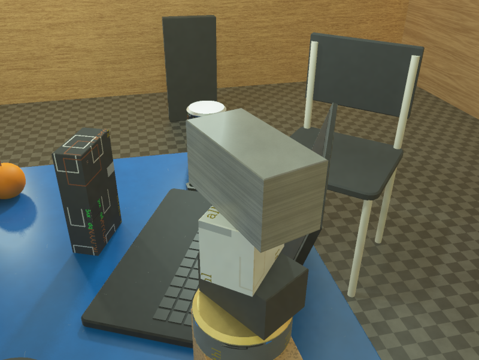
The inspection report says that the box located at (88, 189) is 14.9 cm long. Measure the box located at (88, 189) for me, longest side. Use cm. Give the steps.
Real size: about 14.9 cm (from the question)
Answer: 14.9 cm
